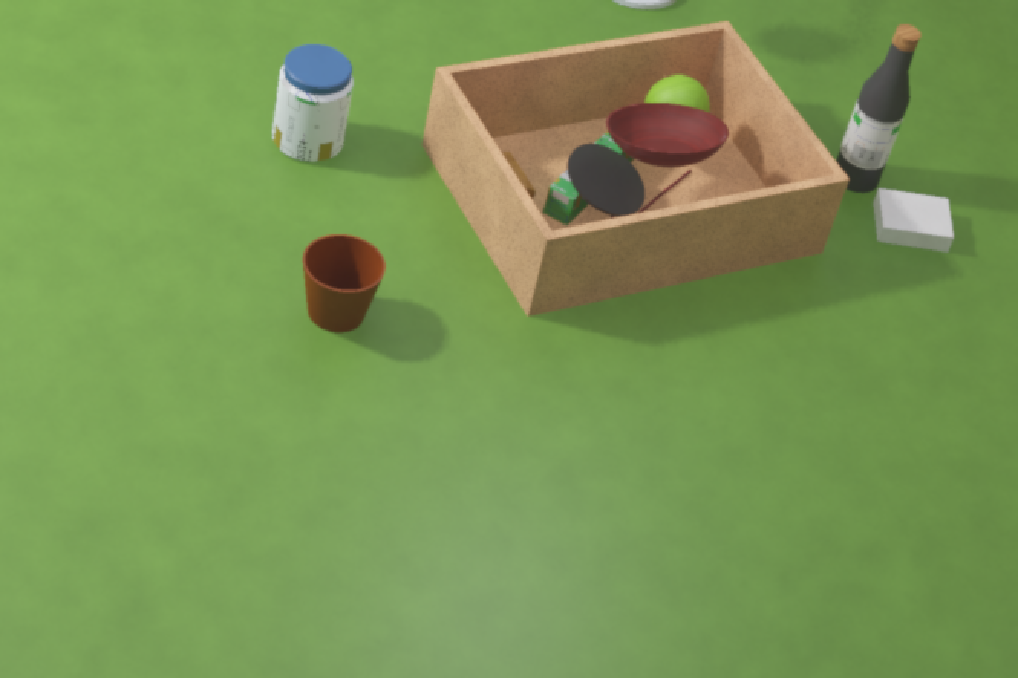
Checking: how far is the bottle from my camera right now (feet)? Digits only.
9.3
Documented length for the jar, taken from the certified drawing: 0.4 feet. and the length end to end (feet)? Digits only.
0.4
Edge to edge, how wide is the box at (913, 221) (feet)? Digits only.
0.3
